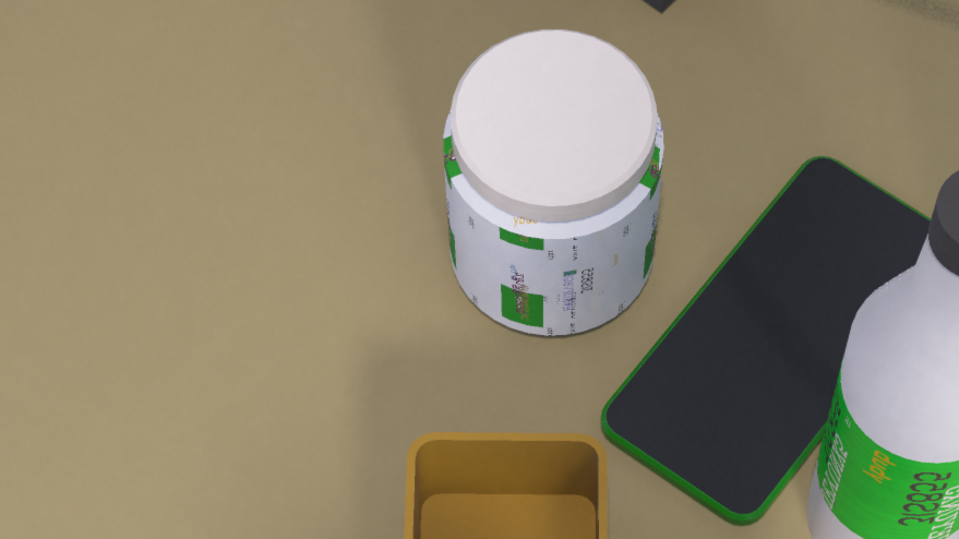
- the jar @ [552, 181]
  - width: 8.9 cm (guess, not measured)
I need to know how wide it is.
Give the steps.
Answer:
Distance ≈ 89.9 cm
Edge pixels: (445, 182), (660, 182)
Size in the image = 660 - 445 = 215 px
Focal length ≈ 2470 px
Physical size = distance · size in the image / focal length = 89.9 · 215 / 2470 = 7.8 cm
